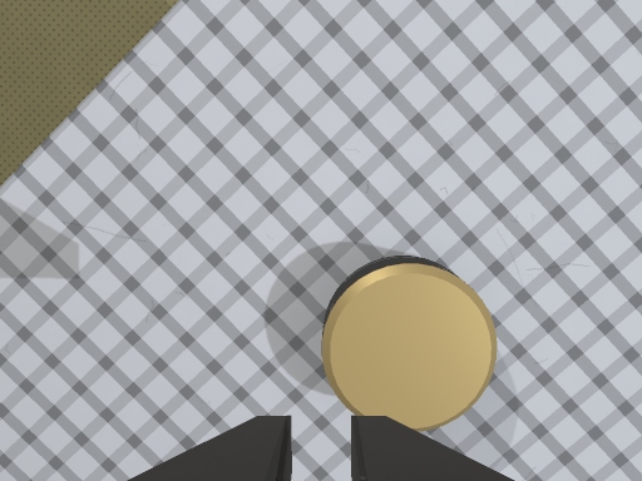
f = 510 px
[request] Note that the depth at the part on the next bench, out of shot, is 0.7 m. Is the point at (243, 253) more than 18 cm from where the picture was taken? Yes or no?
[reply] yes
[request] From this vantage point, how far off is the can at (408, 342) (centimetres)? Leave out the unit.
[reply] 24.4
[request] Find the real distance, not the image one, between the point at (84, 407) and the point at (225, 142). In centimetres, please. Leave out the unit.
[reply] 17
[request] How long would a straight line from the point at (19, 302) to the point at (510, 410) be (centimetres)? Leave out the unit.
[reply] 27.8
